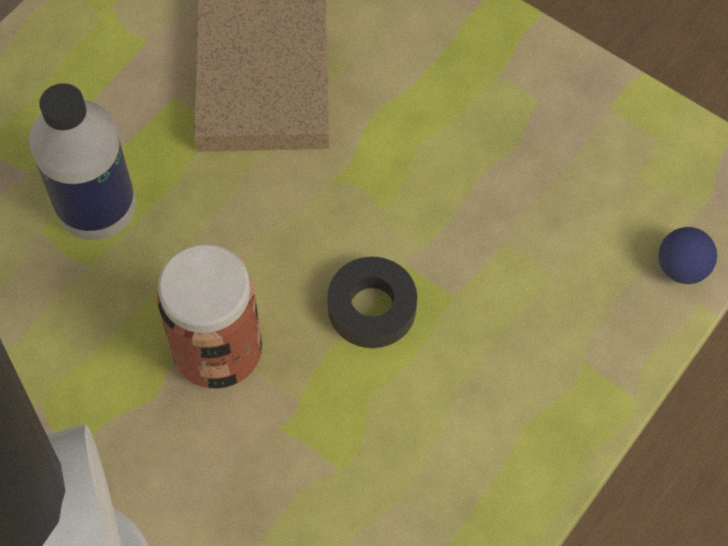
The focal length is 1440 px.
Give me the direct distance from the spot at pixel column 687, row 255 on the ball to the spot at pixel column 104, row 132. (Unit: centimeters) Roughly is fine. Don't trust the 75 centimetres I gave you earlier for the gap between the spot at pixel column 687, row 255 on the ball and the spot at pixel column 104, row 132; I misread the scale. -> 43 centimetres
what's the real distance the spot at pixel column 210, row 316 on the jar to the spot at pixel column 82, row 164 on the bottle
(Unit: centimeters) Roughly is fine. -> 15 centimetres
